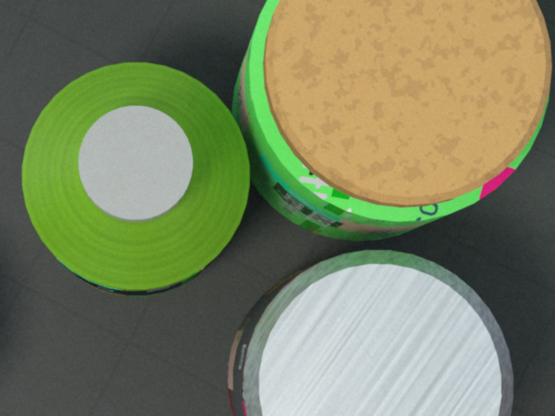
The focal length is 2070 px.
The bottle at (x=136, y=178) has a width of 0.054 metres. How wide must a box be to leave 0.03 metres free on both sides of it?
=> It works out to 0.114 metres.
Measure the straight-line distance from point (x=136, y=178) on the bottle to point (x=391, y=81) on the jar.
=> 0.061 metres
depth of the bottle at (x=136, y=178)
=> 0.46 metres.
